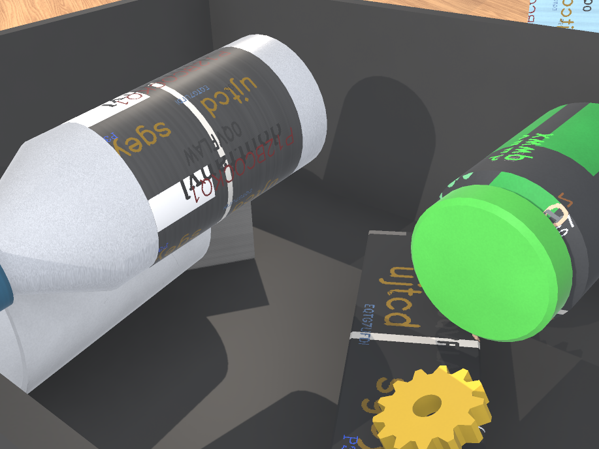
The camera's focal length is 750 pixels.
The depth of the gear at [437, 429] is 0.219 meters.
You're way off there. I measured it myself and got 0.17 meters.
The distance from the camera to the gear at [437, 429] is 0.17 meters.
